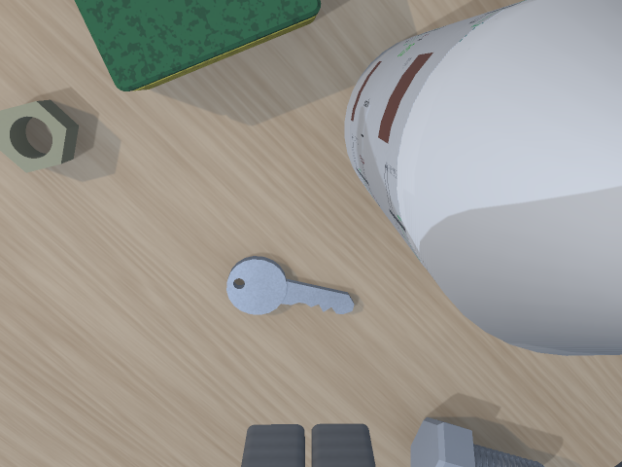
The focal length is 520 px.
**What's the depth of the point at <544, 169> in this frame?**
6.1 cm

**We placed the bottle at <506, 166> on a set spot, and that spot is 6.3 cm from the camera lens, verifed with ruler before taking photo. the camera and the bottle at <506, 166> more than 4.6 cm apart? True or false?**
true

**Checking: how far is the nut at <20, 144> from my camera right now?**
15.7 cm

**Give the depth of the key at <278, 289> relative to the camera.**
17.7 cm

